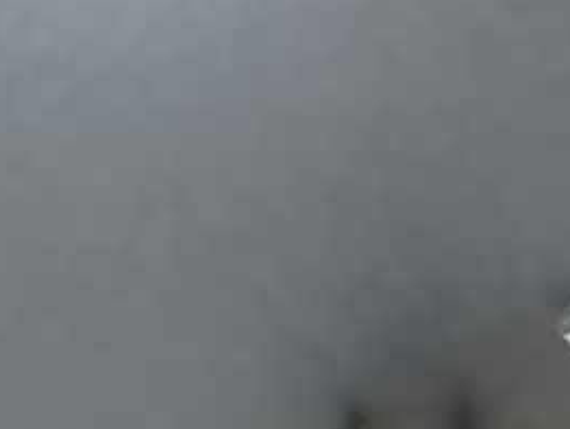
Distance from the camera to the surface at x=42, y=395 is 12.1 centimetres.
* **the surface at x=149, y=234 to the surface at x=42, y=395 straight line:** 3.5 centimetres
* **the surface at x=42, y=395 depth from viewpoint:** 12.1 centimetres
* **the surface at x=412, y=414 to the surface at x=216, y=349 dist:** 2.9 centimetres
